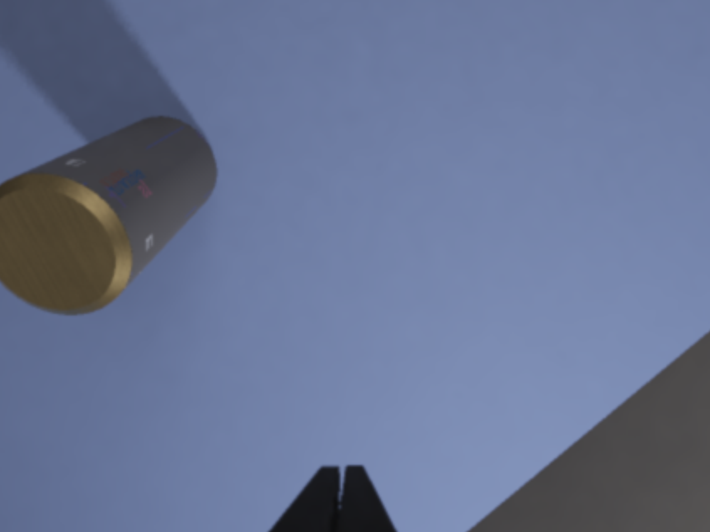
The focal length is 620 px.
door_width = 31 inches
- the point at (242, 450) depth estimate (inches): 16
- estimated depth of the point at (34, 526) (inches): 18
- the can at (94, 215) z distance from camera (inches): 8
